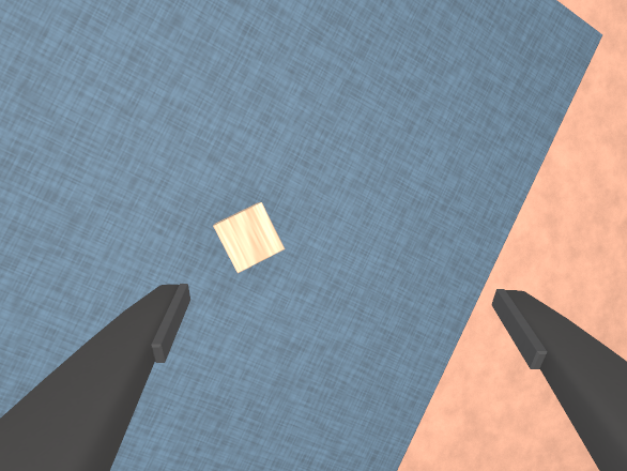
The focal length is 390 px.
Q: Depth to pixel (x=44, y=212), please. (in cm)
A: 27.8 centimetres.
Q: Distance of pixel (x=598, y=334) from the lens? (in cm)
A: 120.2 centimetres.
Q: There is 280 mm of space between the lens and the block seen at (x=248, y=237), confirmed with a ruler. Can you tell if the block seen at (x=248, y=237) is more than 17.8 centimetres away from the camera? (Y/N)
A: Y.
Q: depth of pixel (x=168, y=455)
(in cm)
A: 31.6 centimetres.
